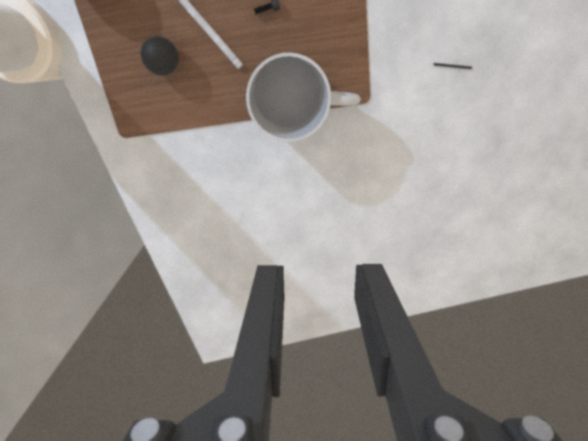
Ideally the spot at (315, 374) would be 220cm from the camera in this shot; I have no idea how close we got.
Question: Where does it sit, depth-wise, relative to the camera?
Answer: about 188.8cm

